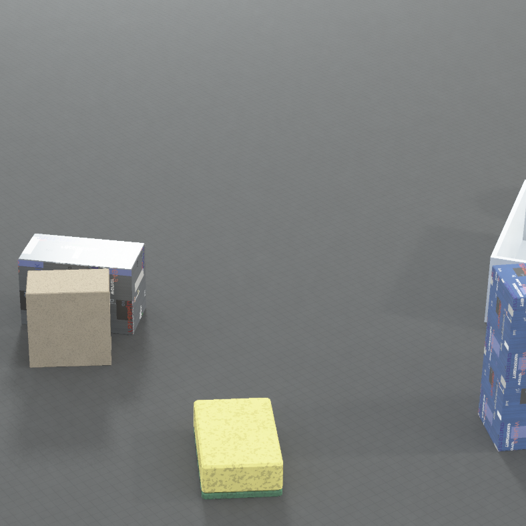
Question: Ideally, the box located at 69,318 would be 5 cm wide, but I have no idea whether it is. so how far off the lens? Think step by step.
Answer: Physical span ≈ 7.9 cm
Edges: (27, 319), (109, 316)
Span in the image = √((109 - 27)² + (319 - 316)²) = 82 px
Focal length ≈ 1590 px
Depth = focal length · physical span / span in the image = 1590 · 7.9 / 82 = 153.2 cm
